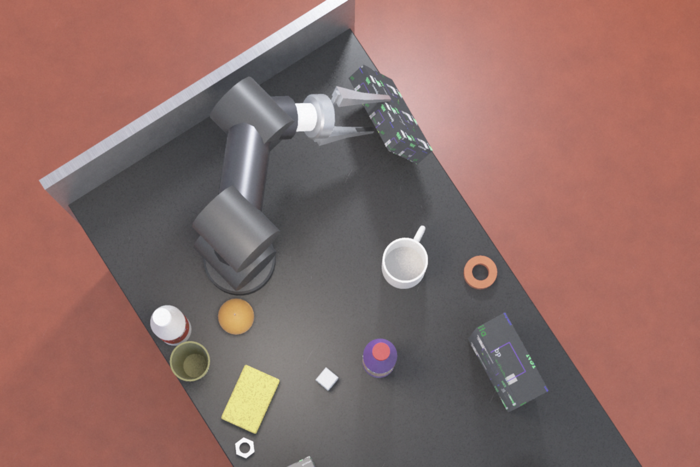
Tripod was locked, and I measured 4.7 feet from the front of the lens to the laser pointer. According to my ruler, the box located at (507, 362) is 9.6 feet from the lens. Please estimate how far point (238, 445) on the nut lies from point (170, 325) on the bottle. 0.9 feet
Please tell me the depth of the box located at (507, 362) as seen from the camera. 9.6 feet
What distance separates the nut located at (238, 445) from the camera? 10.2 feet
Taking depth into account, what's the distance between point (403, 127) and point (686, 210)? 4 feet
